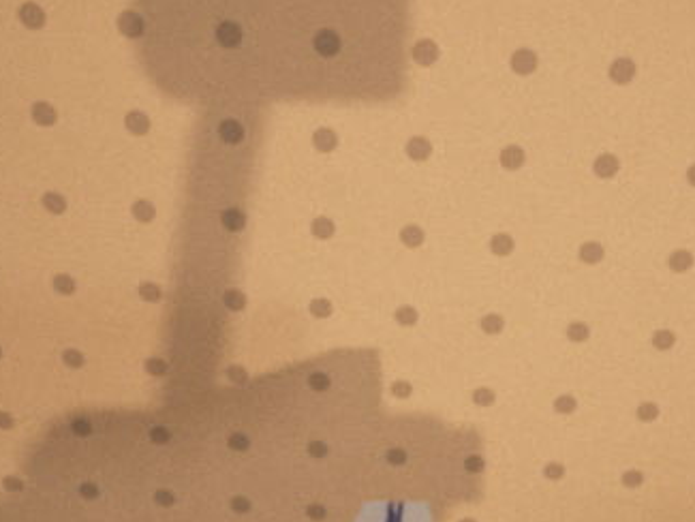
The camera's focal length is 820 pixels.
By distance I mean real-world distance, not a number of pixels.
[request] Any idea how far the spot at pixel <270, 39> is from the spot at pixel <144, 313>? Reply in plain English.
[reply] Just about 7.8 cm.
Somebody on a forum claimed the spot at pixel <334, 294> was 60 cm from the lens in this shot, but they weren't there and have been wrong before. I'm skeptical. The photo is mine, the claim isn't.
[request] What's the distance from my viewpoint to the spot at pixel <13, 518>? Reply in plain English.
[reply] Somewhere near 25 cm.
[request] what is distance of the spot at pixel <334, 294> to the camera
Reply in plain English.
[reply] Around 20.6 cm.
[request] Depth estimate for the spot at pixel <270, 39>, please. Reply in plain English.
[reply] It's roughly 18.4 cm from the lens.
